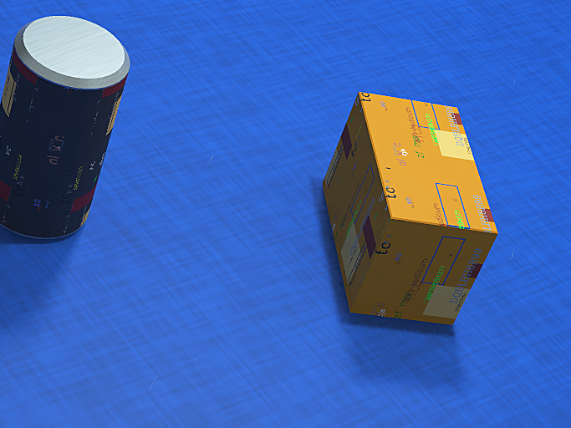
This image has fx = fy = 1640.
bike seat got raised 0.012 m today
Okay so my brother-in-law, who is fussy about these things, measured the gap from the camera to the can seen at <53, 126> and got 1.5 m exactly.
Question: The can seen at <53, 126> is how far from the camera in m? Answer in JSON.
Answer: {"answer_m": 1.5}

